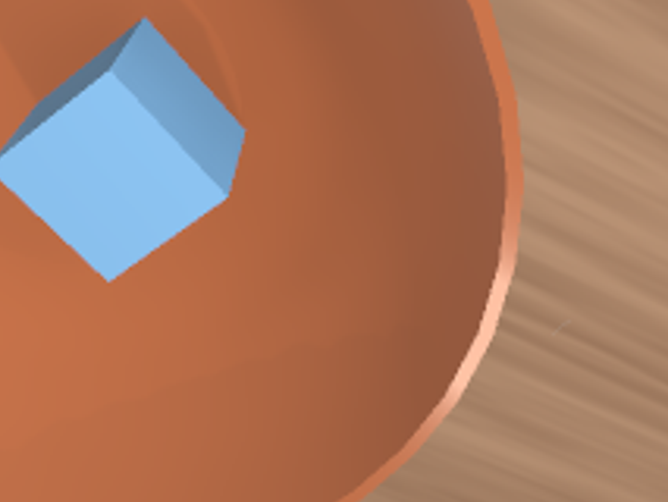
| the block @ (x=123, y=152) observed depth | 18.8 centimetres |
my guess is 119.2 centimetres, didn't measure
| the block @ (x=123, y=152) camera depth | 18.8 centimetres |
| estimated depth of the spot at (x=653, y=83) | 21.6 centimetres |
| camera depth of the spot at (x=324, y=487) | 21.3 centimetres |
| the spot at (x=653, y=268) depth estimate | 24 centimetres |
